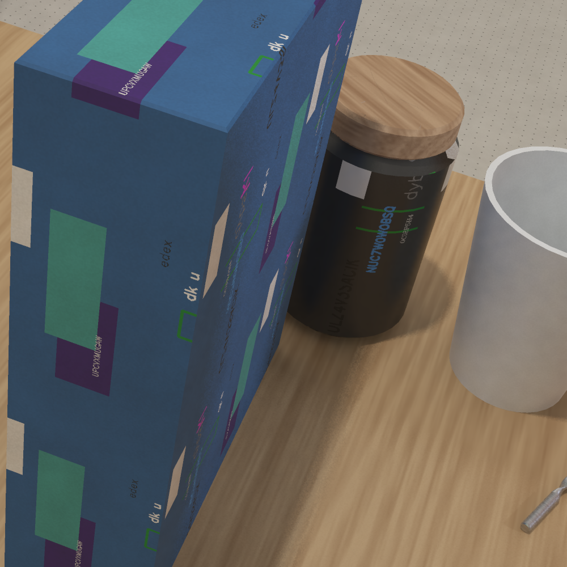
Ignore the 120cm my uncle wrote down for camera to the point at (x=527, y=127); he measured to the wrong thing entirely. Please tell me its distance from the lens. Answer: 210cm
